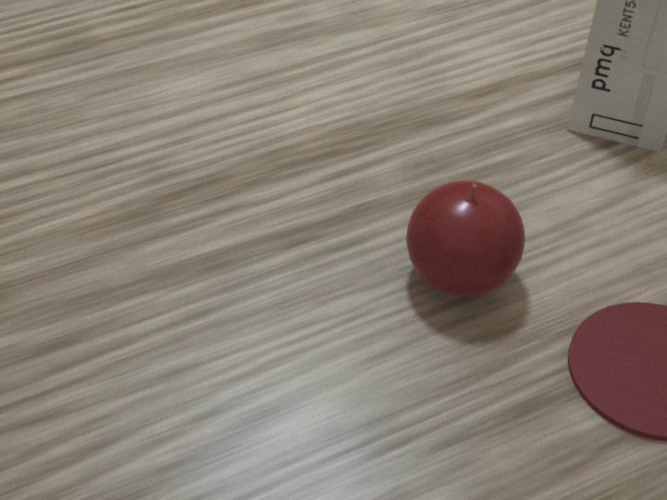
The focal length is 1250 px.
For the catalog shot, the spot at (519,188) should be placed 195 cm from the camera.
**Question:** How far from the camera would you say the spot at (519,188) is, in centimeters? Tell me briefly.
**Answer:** Roughly 84.2 centimeters from the viewpoint.

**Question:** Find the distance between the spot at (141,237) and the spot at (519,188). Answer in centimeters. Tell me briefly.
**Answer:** Close to 25.5 centimeters.

